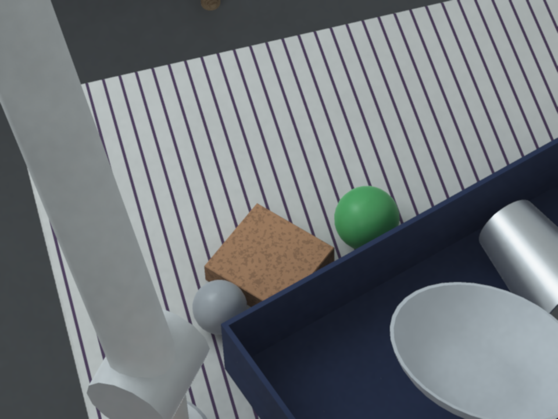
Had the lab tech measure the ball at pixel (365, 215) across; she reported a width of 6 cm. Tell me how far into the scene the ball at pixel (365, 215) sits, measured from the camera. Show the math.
Real span = 6.0 cm (given)
Edges: (336, 229), (392, 198)
Apparent span = √((392 - 336)² + (229 - 198)²) = 64 px
Focal length ≈ 2000 px
Depth = focal length · real span / apparent span = 2000 · 6.0 / 64 = 187.5 cm
